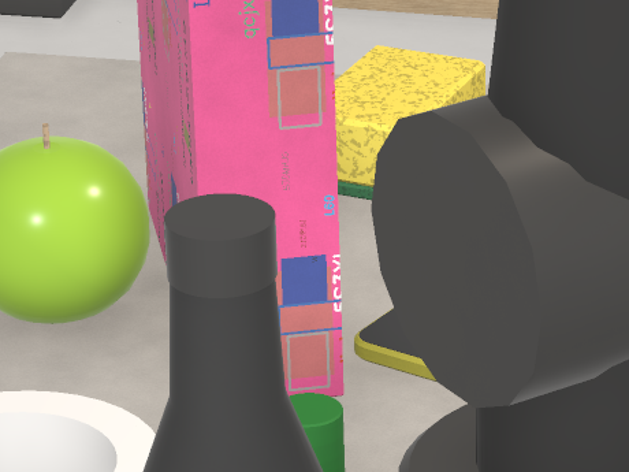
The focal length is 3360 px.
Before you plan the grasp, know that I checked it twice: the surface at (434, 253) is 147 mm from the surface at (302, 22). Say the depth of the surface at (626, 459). about 1126 mm
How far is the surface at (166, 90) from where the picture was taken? about 1330 mm
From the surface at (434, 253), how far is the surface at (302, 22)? 147 mm
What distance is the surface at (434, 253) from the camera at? about 1115 mm
